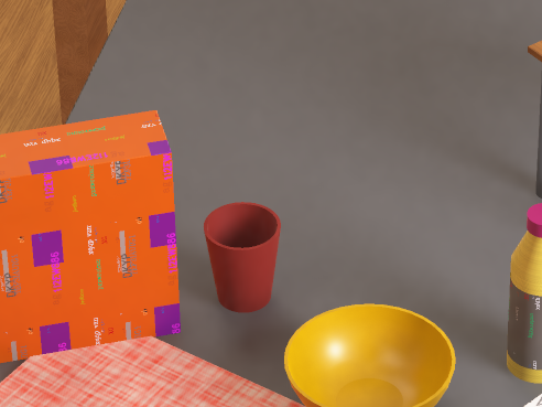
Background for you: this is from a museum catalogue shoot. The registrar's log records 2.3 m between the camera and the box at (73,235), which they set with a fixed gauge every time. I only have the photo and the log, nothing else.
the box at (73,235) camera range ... 2.3 m.
